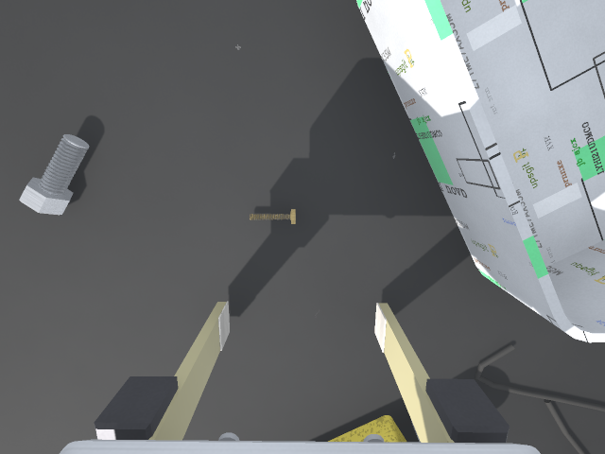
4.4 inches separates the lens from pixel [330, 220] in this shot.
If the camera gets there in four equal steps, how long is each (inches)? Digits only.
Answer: 1.1
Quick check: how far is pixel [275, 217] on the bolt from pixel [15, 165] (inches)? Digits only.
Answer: 3.7
